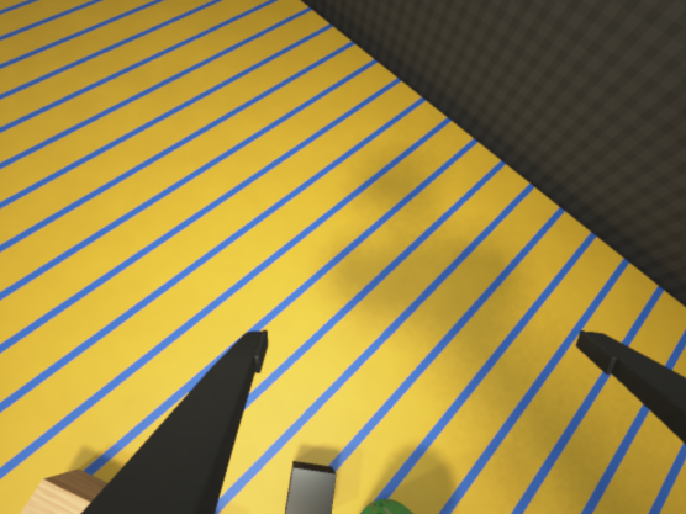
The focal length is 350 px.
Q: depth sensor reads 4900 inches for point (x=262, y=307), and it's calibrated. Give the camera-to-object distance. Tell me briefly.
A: I think there's been a mix-up: it looks like 15.7 inches, not 4900 inches.
